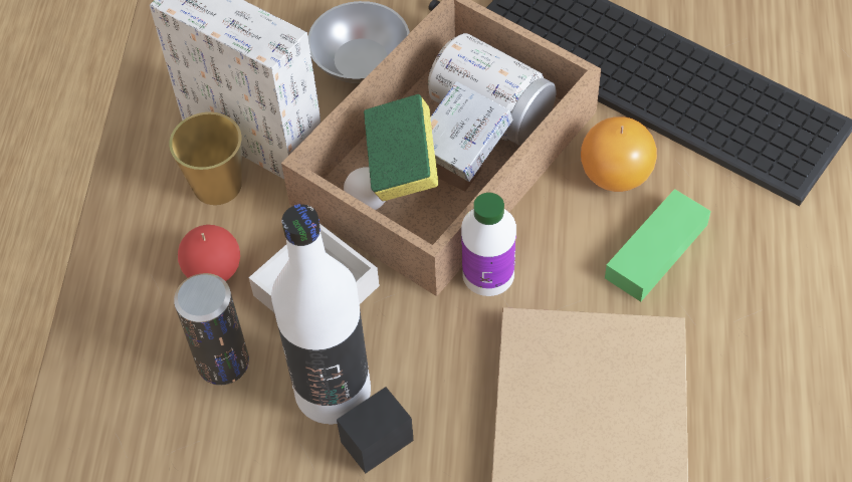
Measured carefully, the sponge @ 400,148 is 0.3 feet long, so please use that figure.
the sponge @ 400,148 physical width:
0.2 feet.
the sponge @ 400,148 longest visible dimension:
0.3 feet.
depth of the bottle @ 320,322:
3.6 feet.
